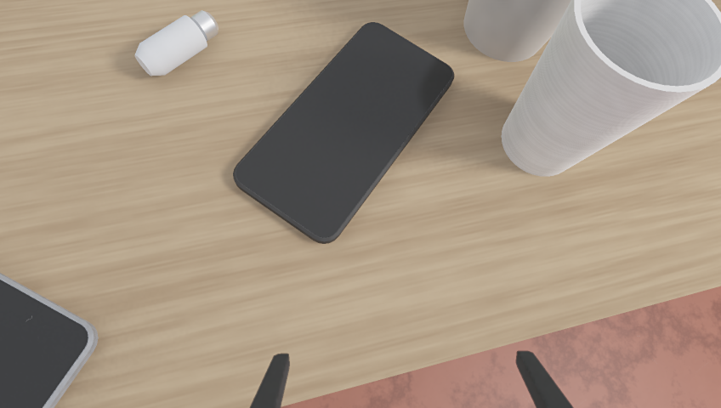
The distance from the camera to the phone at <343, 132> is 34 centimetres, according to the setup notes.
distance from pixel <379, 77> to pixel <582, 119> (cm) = 16
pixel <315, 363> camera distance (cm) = 29
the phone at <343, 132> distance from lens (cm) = 34
